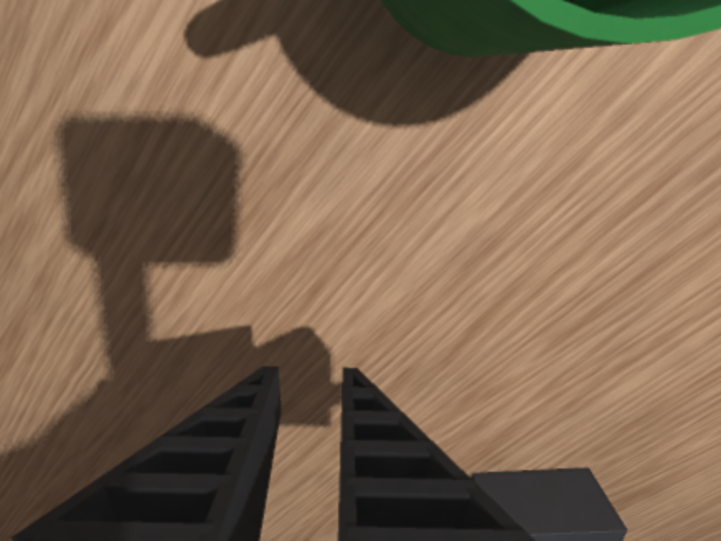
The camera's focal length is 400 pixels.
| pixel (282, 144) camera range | 14.4 cm. |
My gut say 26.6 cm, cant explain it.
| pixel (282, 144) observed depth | 14.4 cm. |
